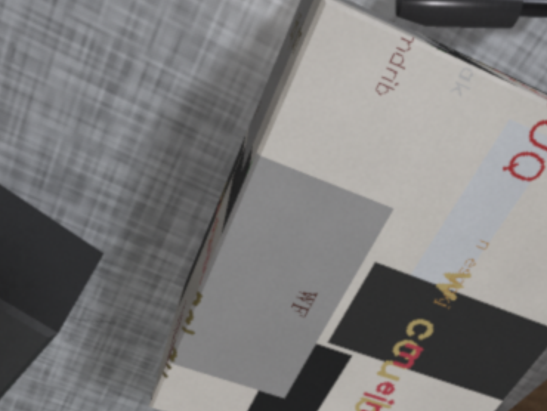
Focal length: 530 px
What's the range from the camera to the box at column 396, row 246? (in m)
0.101
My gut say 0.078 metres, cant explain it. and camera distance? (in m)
0.101
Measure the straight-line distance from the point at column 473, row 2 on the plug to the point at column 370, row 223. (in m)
0.056
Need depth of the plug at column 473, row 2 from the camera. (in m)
0.115
